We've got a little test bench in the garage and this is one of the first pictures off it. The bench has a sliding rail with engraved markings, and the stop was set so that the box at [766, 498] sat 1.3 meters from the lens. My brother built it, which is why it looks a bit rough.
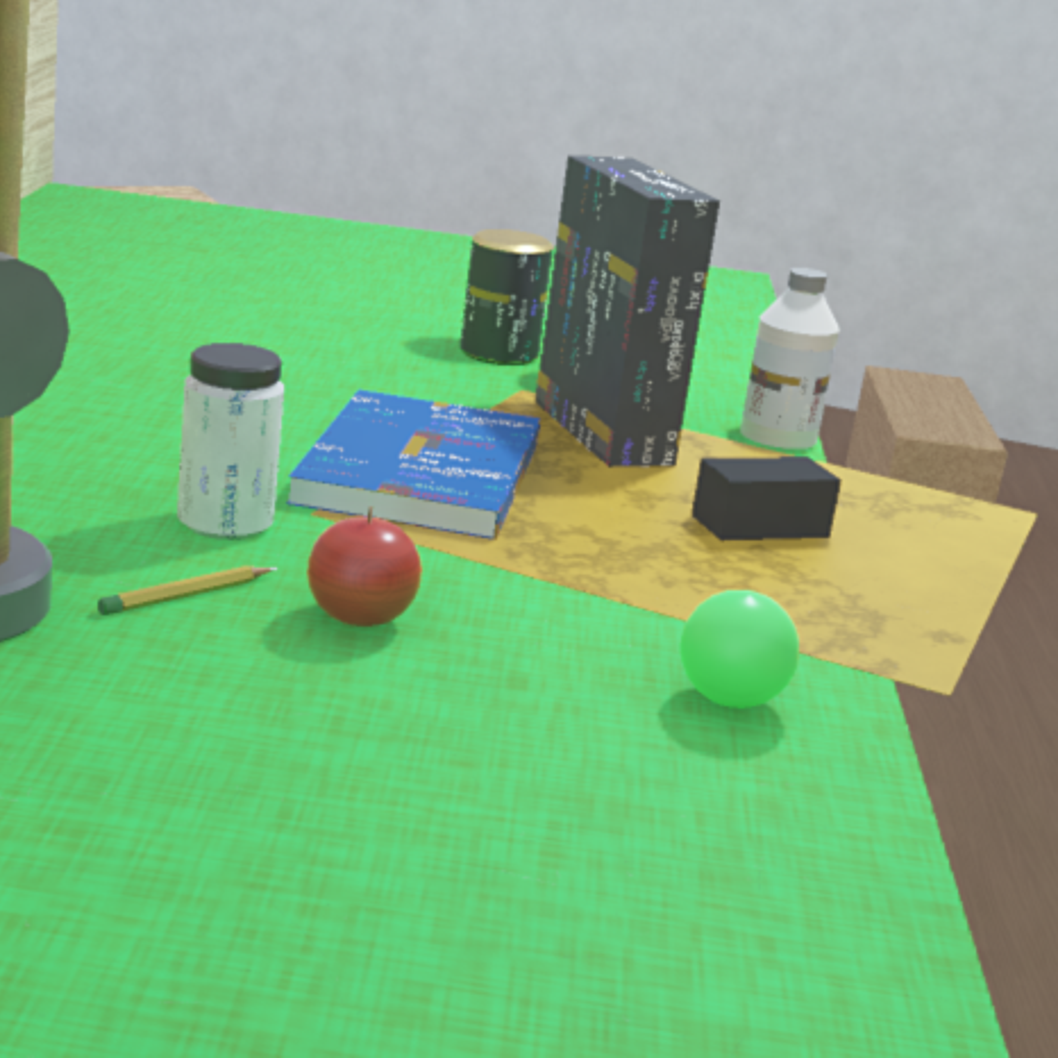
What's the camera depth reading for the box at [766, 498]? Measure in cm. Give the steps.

Depth = 130.0 cm (given)
No estimate is needed, so the answer is 130.0 cm.
